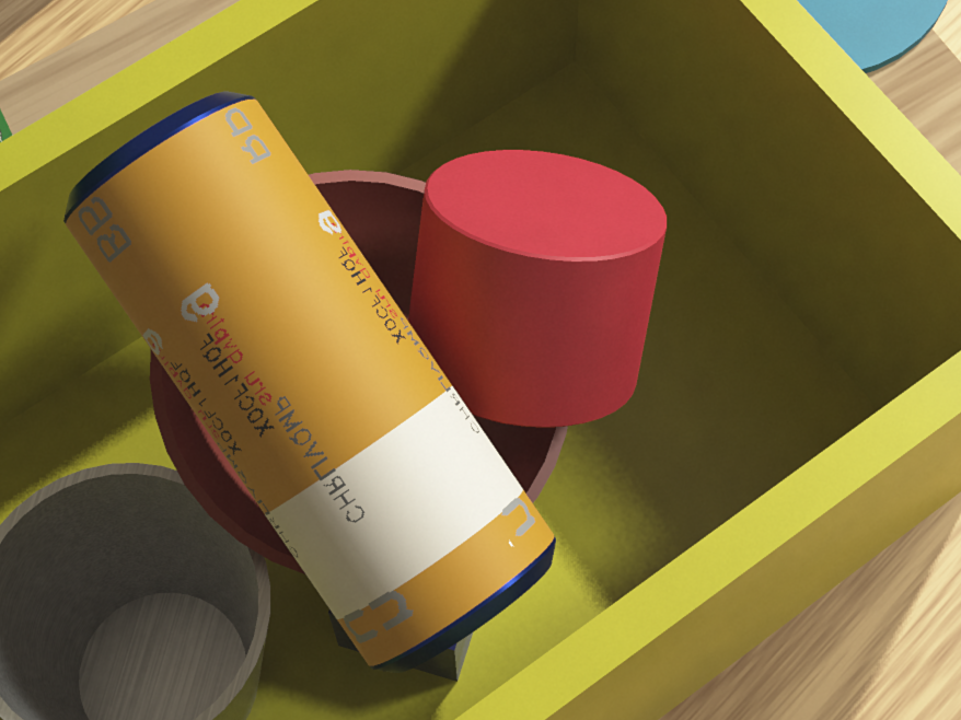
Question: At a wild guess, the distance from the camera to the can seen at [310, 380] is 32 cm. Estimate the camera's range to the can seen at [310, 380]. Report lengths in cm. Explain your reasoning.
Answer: Real span ≈ 13.3 cm
Opposite edges: (141, 133), (480, 626)
Span in pixels = √((480 - 141)² + (626 - 133)²) = 598 px
Focal length ≈ 1940 px
Depth = focal length × real span / span in pixels = 1940 × 13.3 / 598 = 43.1 cm
